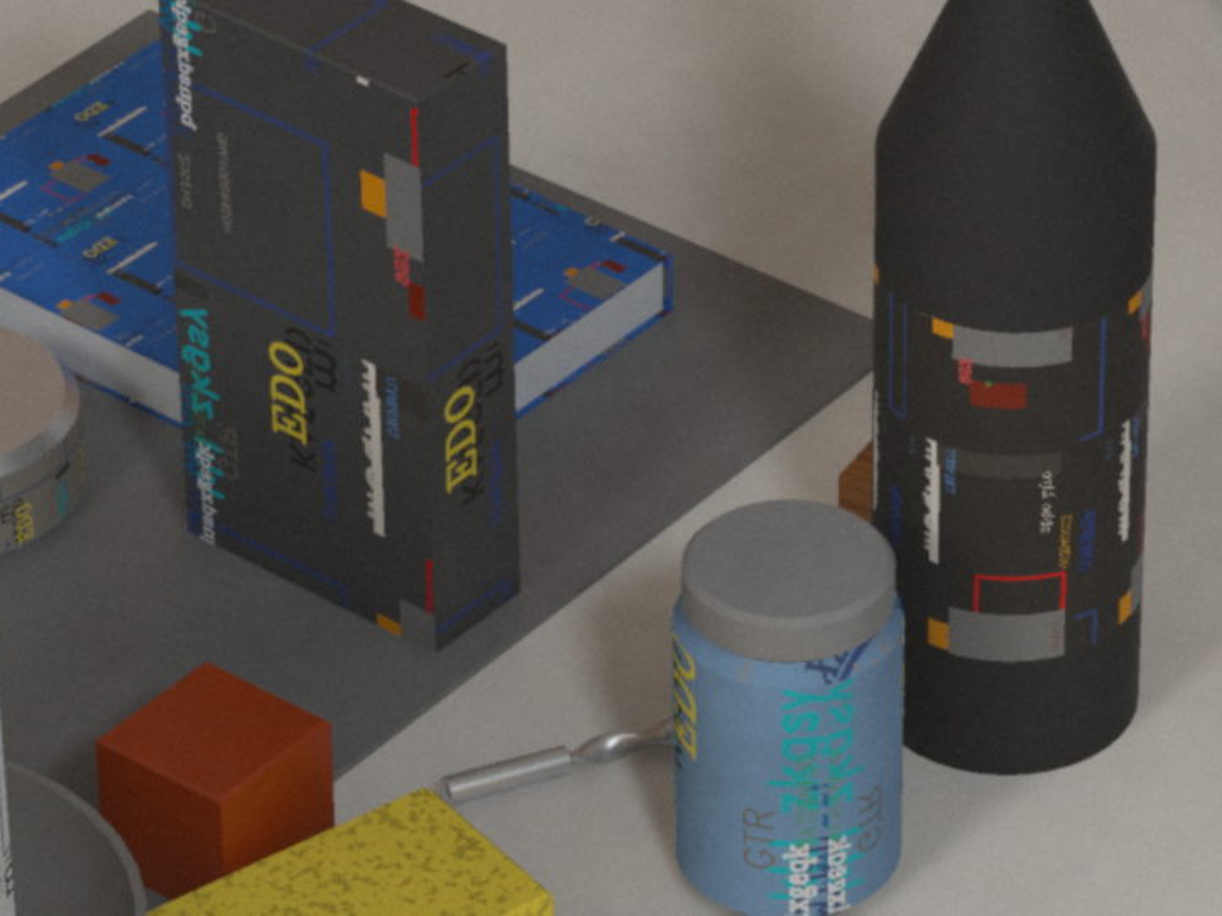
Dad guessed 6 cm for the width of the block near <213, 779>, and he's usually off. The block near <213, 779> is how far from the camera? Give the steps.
Physical size ≈ 6.6 cm
Edge pixels: (104, 819), (323, 720)
Apparent size = √((323 − 104)² + (819 − 720)²) = 240 px
Focal length ≈ 7360 px
Distance from the camera = focal length × physical size / apparent size = 7360 × 6.6 / 240 = 202.4 cm
